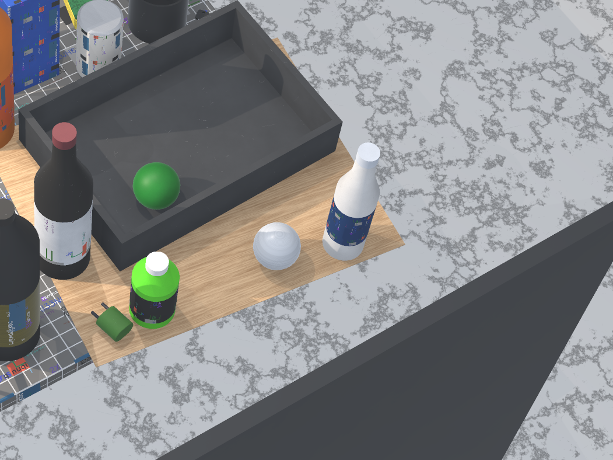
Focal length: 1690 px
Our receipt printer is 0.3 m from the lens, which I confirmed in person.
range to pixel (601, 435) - 3.11 m
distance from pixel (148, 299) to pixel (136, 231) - 0.11 m
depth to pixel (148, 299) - 2.23 m
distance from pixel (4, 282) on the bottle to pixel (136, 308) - 0.25 m
